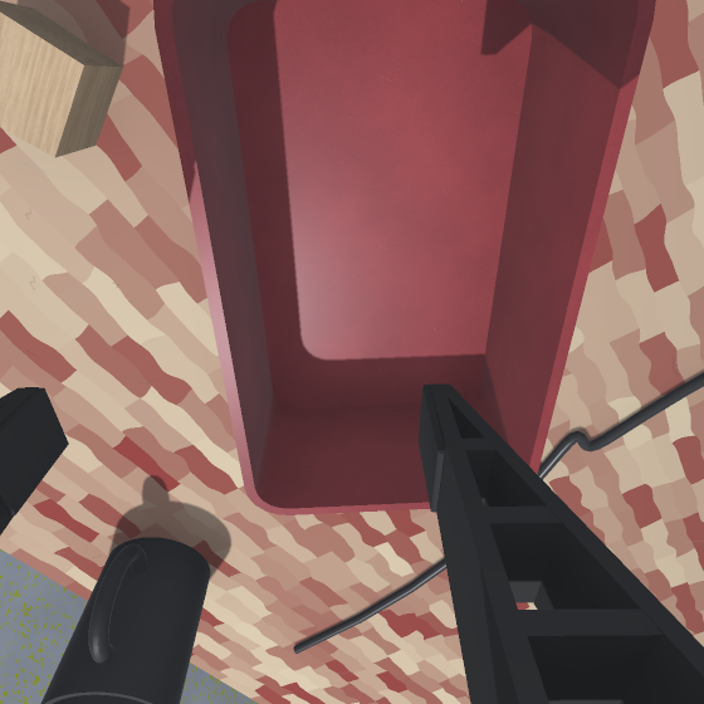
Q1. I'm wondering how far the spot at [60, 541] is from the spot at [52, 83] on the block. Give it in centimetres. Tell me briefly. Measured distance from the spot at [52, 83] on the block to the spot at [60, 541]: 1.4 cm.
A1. 1.4 cm can't be right. It looks like about 30.4 cm.

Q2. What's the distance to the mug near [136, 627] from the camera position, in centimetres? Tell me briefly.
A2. The depth is 28.1 cm.

